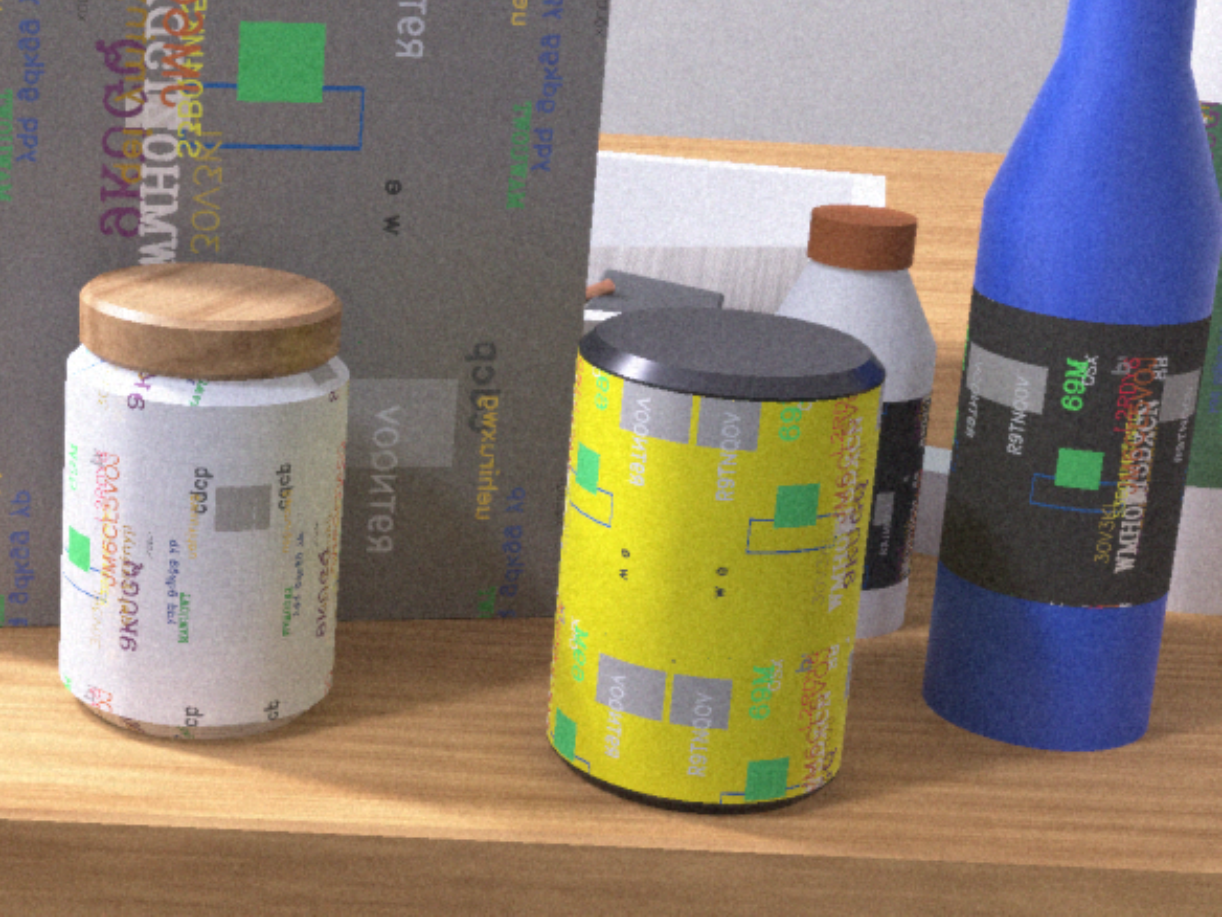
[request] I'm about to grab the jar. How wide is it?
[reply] 7 centimeters
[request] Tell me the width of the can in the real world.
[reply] 7.2 centimeters
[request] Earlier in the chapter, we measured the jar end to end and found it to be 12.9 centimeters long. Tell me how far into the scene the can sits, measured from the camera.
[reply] 62 centimeters
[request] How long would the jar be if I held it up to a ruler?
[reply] 12.9 centimeters
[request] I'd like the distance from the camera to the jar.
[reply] 64.7 centimeters
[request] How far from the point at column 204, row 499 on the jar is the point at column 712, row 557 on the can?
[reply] 13 centimeters
